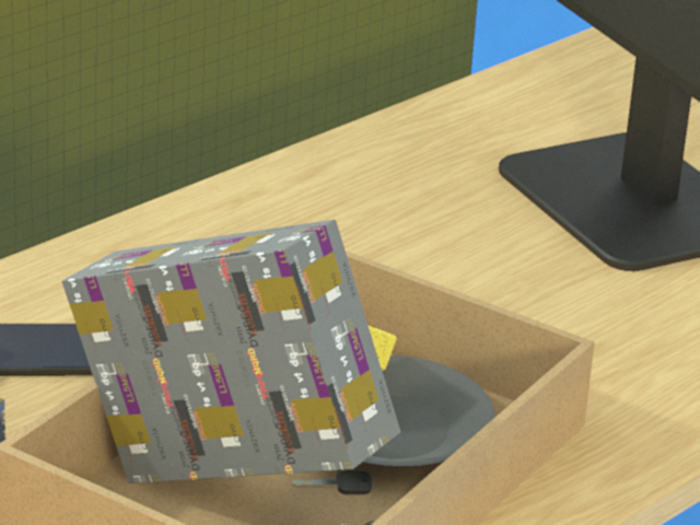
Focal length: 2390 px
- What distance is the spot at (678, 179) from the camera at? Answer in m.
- roughly 2.1 meters
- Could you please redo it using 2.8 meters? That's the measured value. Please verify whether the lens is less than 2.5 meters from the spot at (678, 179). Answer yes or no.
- no
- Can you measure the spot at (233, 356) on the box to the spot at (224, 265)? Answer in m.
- roughly 0.1 meters
